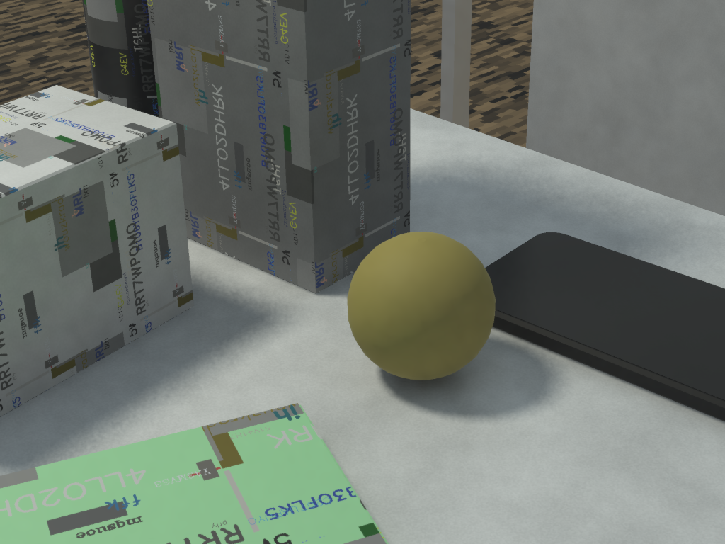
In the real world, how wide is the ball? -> About 52 millimeters.
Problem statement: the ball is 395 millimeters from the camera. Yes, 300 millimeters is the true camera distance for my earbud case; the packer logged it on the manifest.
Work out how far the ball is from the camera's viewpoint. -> 395 millimeters.
